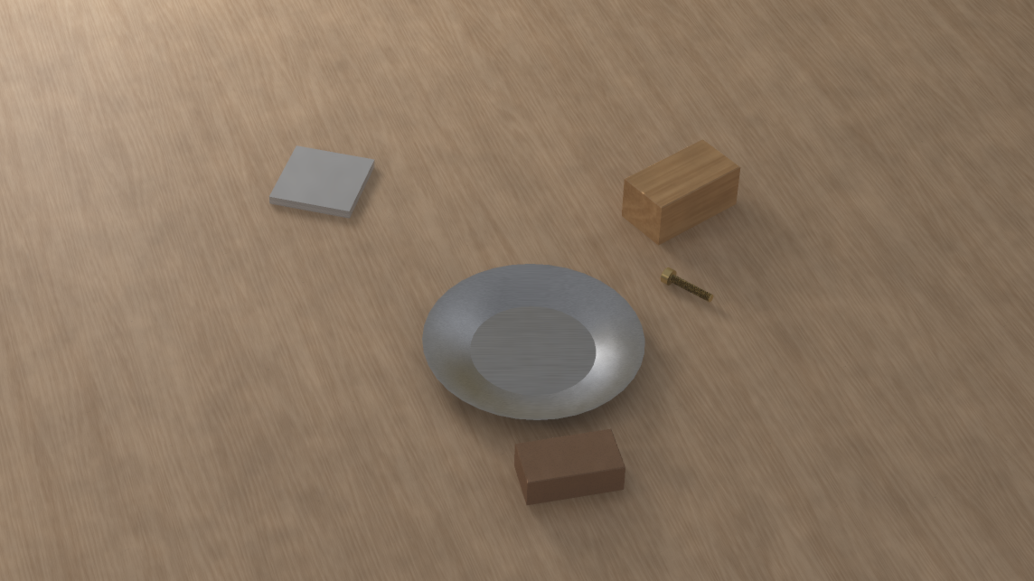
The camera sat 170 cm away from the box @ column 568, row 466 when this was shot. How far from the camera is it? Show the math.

Distance = 170.0 cm (from the question)
No estimate is needed, so the answer is 170.0 cm.
